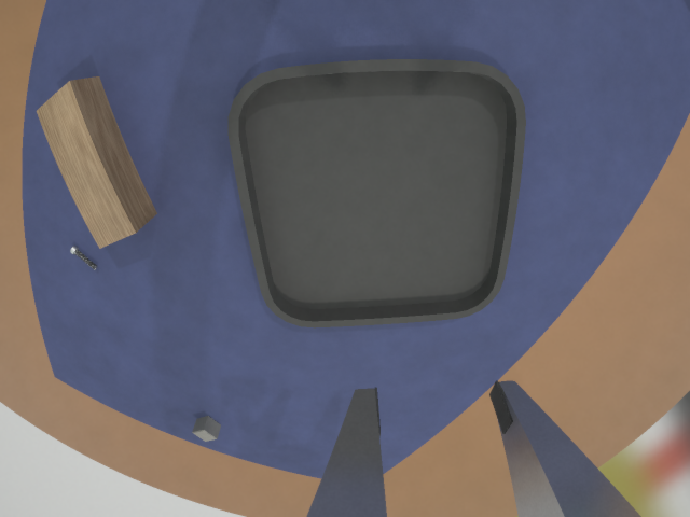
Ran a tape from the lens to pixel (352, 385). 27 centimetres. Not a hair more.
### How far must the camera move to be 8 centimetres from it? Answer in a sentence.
It works out to 19 centimetres.

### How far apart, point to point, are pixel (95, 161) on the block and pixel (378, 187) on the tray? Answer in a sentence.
Measured in 3D, the distance from pixel (95, 161) on the block to pixel (378, 187) on the tray is 16 centimetres.

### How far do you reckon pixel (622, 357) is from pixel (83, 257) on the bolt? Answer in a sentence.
The vector from pixel (83, 257) on the bolt to pixel (622, 357) has a length of 200 centimetres.

